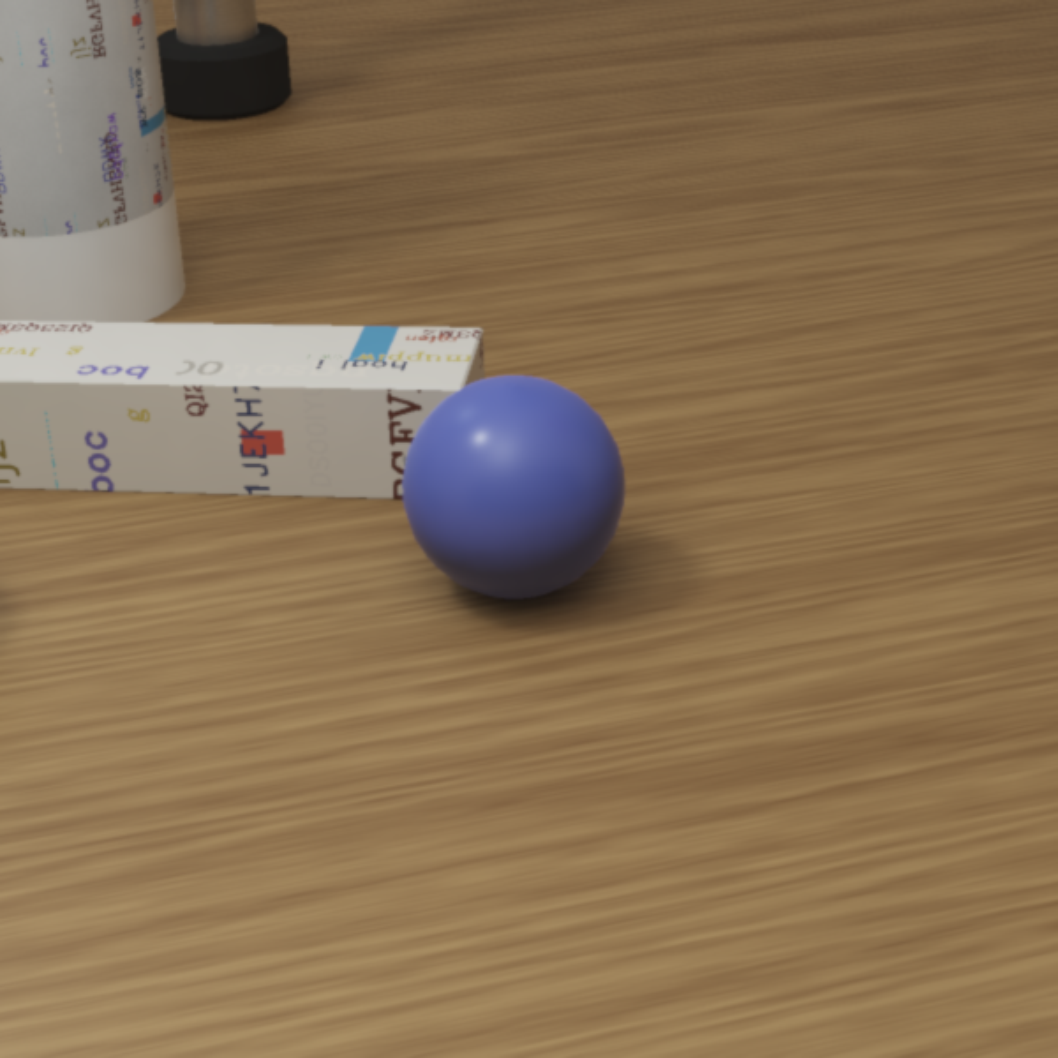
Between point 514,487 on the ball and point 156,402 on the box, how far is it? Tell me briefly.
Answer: Straight line: 5.5 inches.
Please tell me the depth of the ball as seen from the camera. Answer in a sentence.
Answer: The camera is 19.5 inches from the ball.
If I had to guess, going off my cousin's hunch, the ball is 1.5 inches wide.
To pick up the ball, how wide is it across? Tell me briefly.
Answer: Around 2.3 inches, I'd say.
